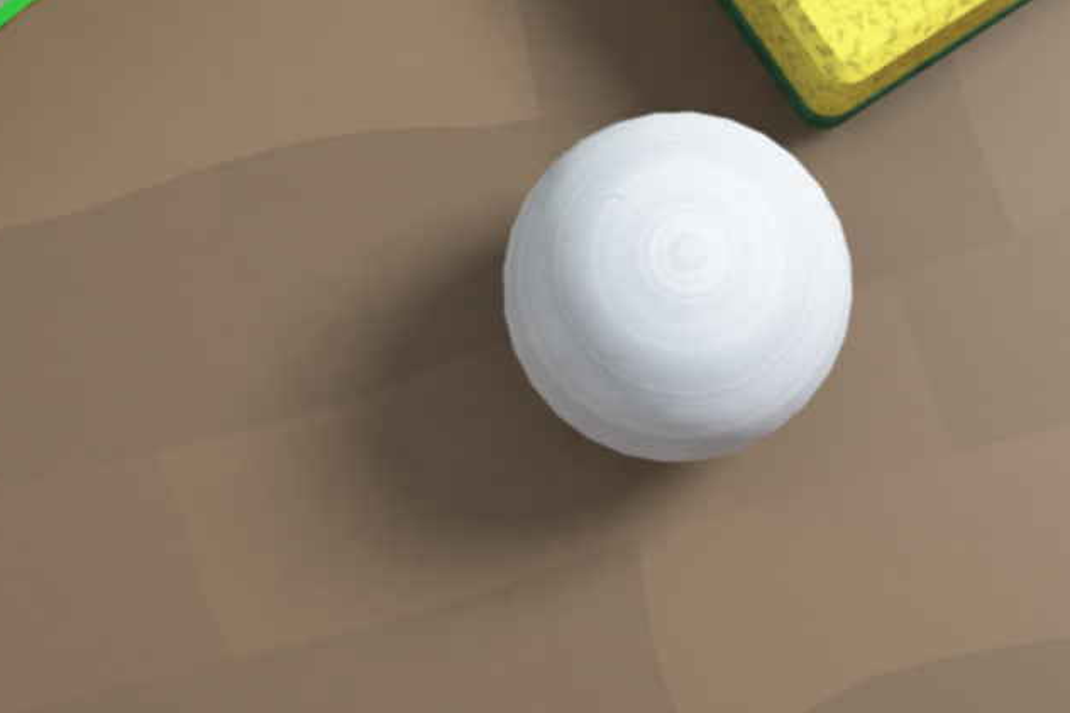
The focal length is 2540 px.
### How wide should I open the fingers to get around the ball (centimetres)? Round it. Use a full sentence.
The width across the ball works out to 4 cm.

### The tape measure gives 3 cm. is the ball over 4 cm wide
No.

